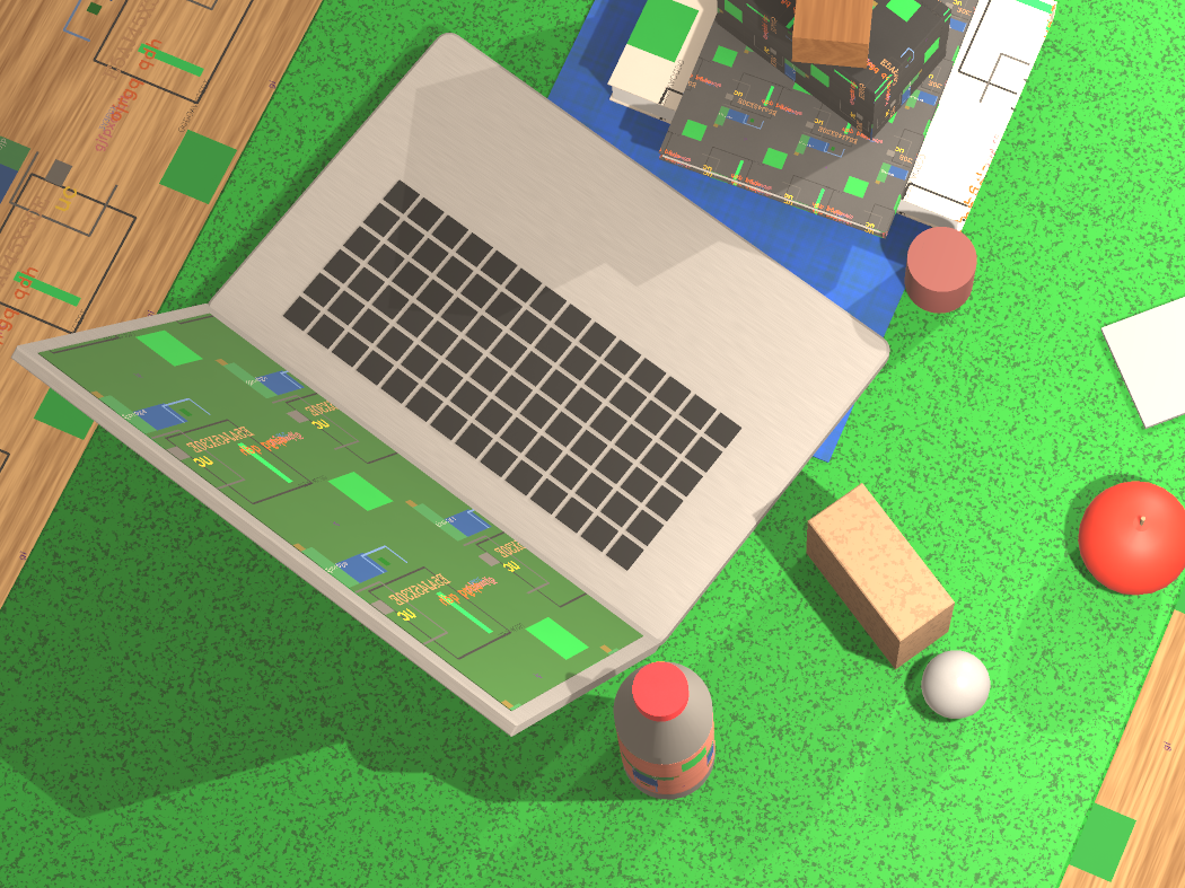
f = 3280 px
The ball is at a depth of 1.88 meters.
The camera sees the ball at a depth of 1.88 meters.
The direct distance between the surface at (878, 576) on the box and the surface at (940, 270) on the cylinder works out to 0.2 meters.
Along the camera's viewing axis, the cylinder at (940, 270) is 1.96 meters out.
